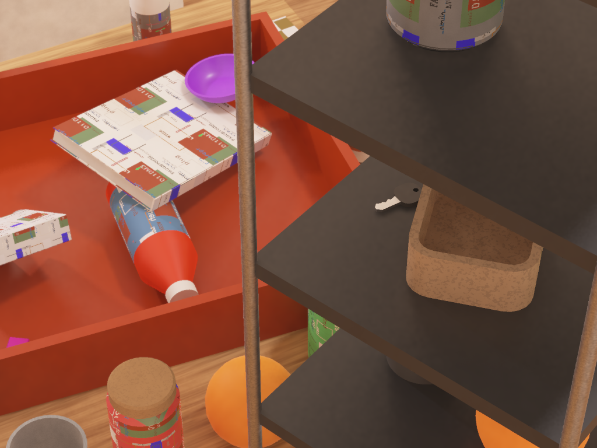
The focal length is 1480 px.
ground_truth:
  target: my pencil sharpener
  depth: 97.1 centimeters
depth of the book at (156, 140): 152.4 centimeters
